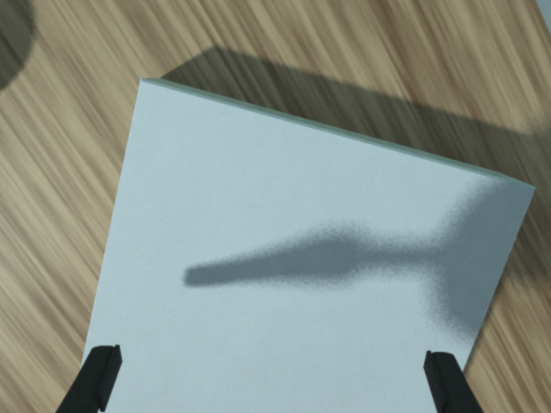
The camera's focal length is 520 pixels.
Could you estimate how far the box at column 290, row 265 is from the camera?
17.1 centimetres.

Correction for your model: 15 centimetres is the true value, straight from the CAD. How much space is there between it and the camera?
15 centimetres.

